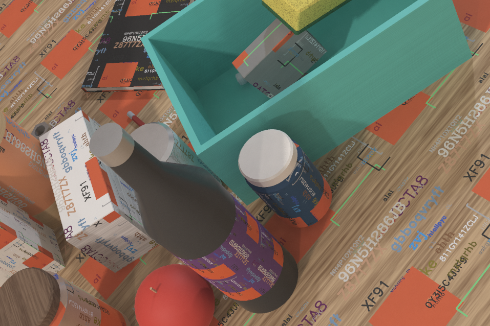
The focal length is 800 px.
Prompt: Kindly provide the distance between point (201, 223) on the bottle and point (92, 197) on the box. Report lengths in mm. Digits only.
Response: 237

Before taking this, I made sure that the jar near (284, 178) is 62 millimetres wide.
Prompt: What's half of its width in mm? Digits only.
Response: 31

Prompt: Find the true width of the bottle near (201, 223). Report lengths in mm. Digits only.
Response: 74

